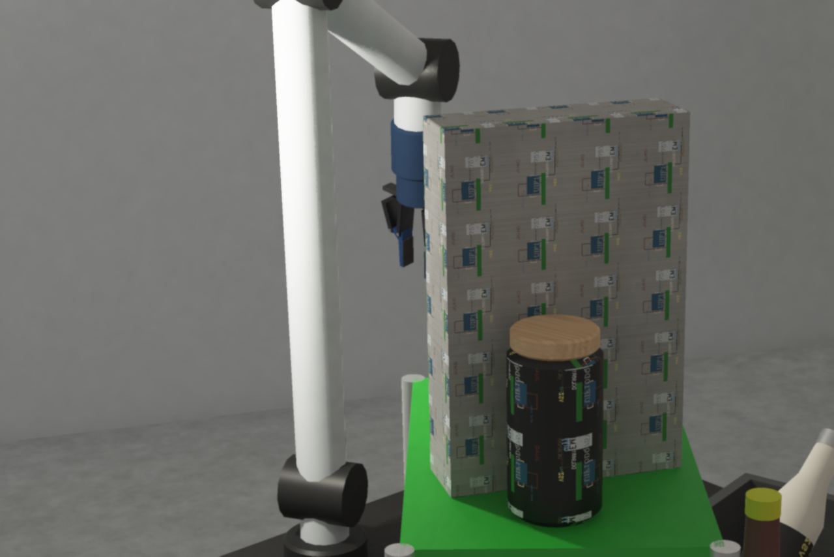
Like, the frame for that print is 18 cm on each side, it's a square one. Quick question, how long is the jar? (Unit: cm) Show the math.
Distance ≈ 121.7 cm
Edge pixels: (555, 314), (555, 527)
Size in pixels = 527 - 314 = 213 px
Focal length ≈ 1660 px
Real size = distance · size in pixels / focal length = 121.7 · 213 / 1660 = 15.6 cm
